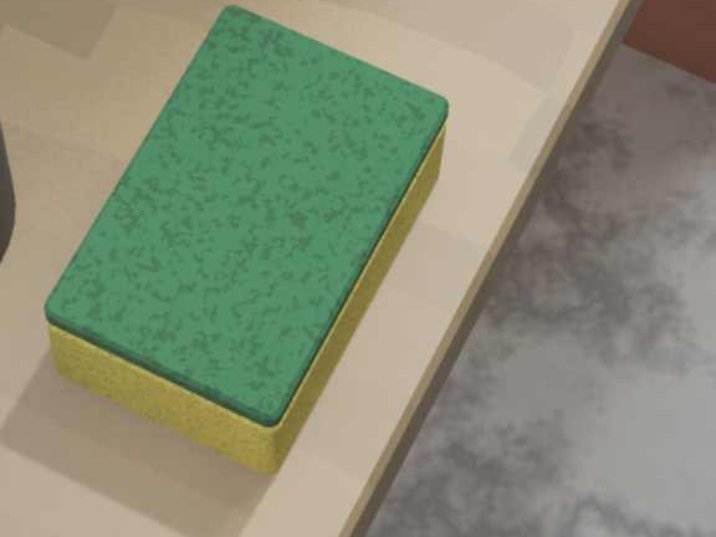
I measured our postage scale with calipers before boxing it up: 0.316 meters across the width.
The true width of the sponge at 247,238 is 0.063 meters.
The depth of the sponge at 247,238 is 0.523 meters.
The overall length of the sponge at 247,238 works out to 0.092 meters.
